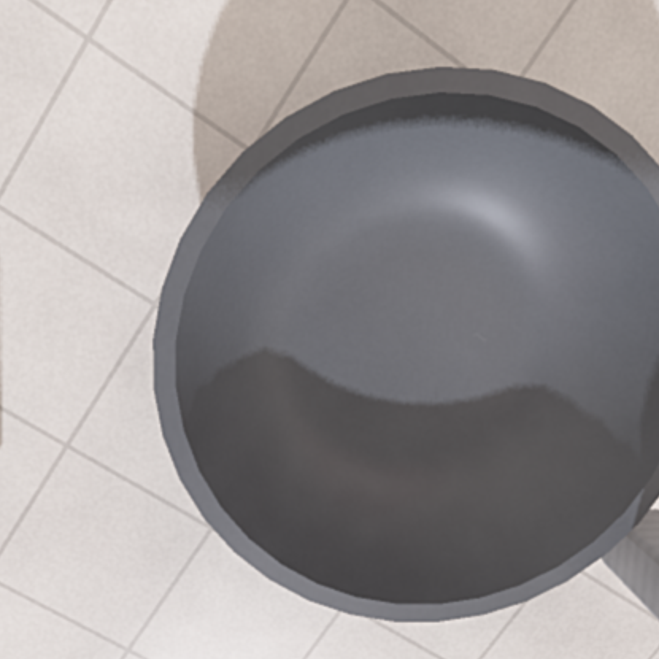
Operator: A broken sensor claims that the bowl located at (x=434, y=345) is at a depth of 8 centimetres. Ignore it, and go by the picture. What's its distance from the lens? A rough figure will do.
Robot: About 10 centimetres.
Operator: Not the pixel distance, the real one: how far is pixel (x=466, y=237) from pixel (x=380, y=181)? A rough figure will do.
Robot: About 2 centimetres.
